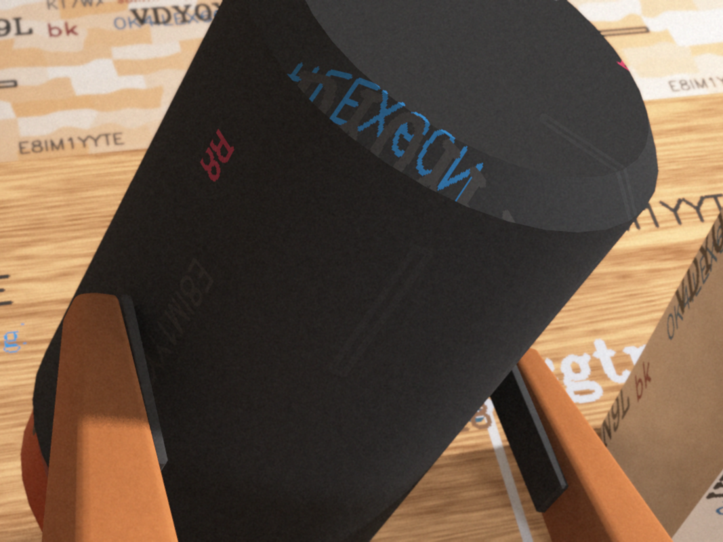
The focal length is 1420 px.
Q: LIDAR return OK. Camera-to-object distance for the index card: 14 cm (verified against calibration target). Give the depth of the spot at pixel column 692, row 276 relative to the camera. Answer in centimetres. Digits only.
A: 40.4
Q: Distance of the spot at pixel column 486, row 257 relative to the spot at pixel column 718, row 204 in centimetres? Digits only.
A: 35.2
